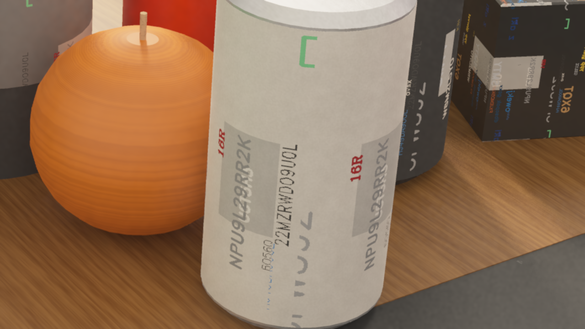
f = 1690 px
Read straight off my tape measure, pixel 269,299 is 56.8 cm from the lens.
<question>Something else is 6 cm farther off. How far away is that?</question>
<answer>62.8 cm</answer>
